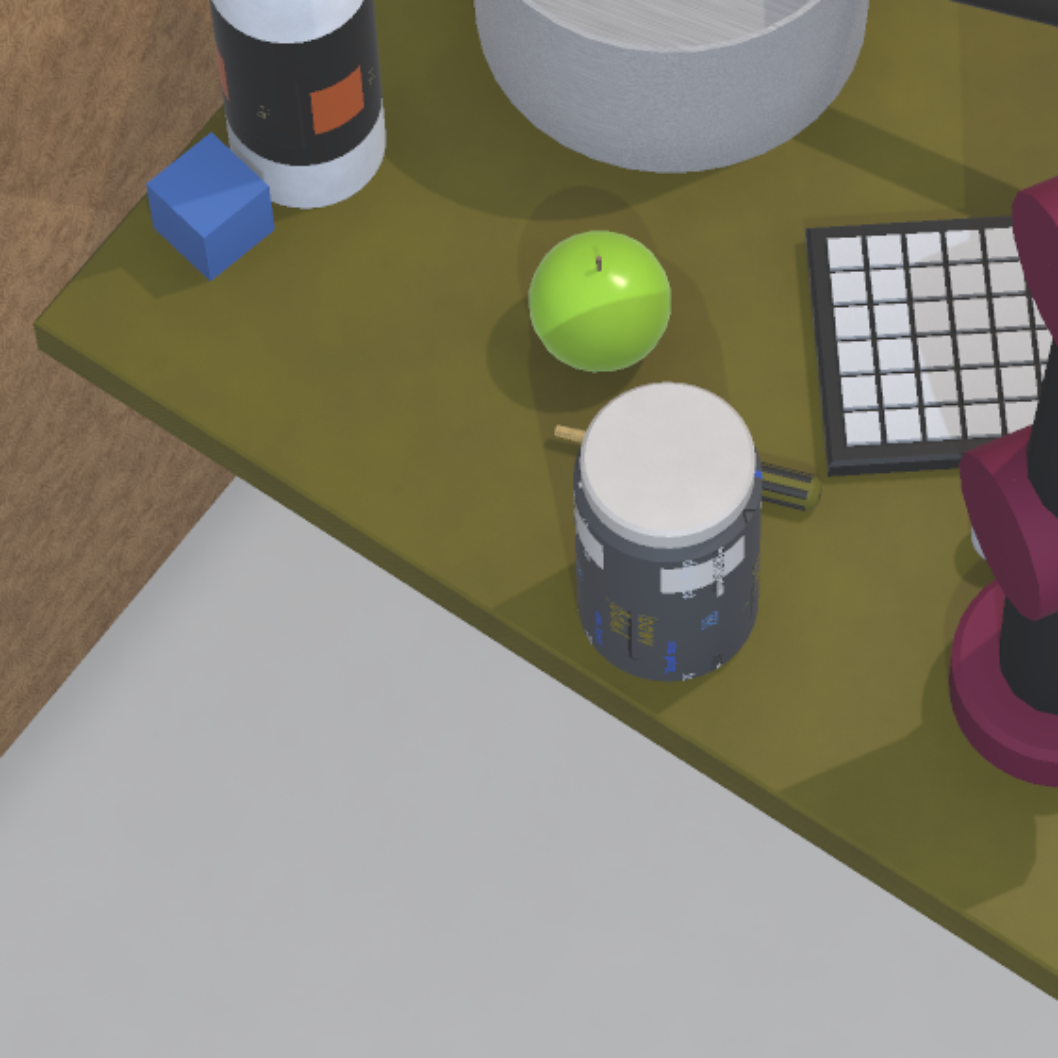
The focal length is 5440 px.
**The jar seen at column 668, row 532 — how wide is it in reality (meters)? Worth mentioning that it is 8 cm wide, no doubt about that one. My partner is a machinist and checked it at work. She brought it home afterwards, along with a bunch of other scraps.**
0.08 metres

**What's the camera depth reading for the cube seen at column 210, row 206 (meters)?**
About 2.54 metres

